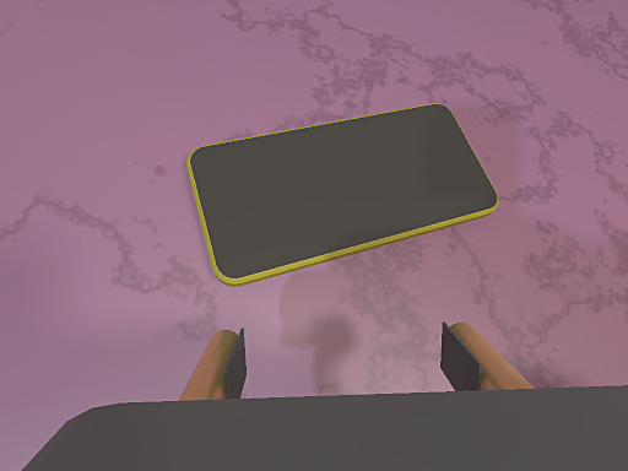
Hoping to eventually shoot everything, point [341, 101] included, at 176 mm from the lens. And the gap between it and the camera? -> 220 mm
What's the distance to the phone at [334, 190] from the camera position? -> 187 mm
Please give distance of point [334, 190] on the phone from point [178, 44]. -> 131 mm
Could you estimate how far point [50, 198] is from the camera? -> 173 mm
